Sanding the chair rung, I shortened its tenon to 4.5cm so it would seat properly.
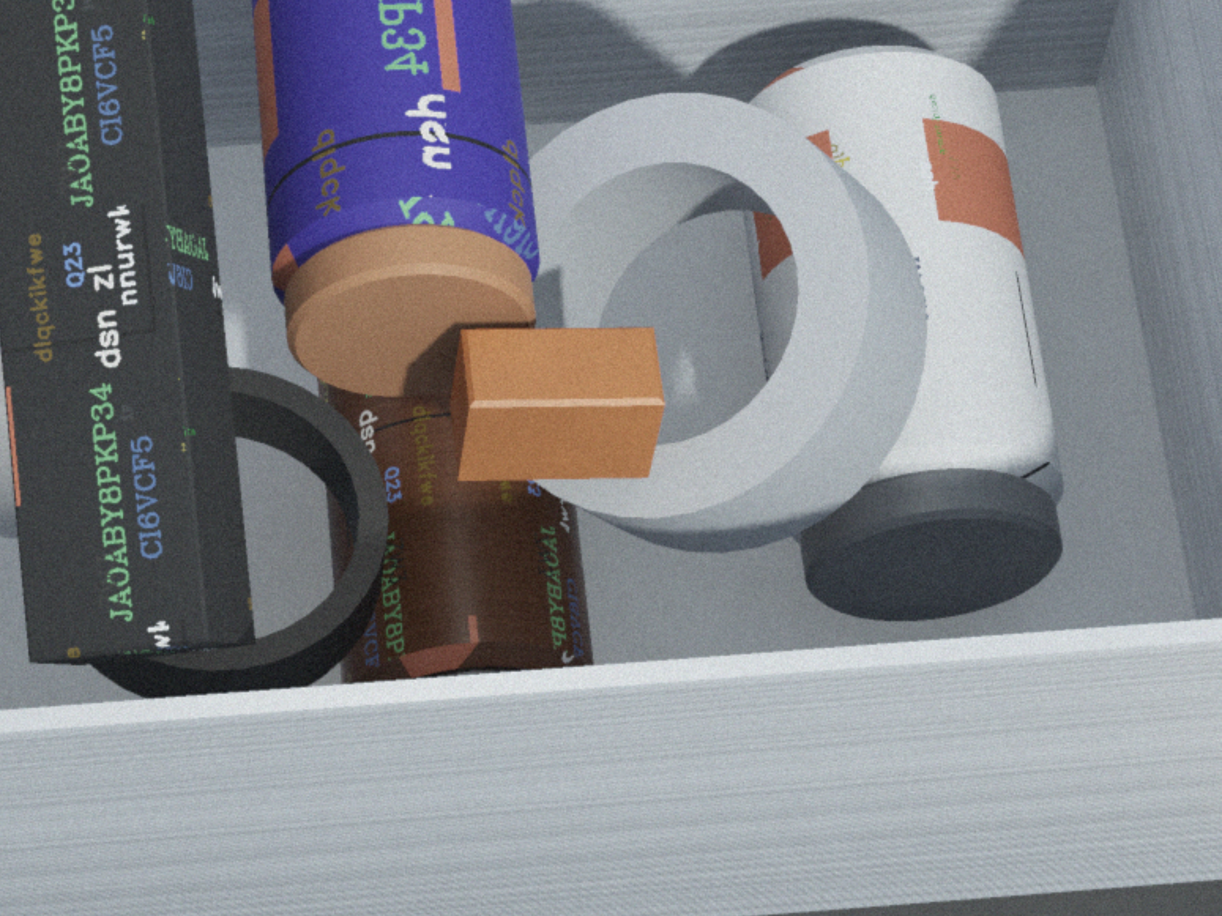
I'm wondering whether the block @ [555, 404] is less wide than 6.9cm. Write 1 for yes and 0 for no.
1
